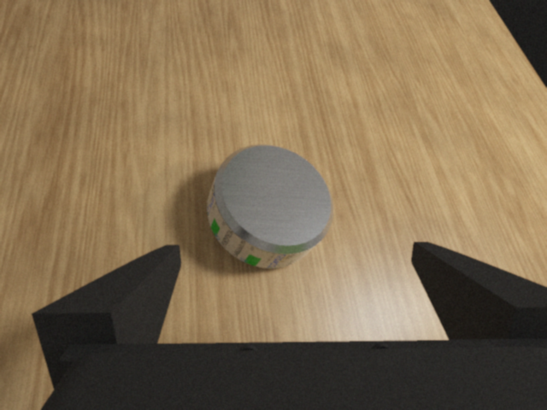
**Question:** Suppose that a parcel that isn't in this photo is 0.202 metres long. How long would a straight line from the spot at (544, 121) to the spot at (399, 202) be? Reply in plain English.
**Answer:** I get 0.319 metres.

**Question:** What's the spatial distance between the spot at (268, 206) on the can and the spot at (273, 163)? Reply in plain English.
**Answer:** About 0.035 metres apart.

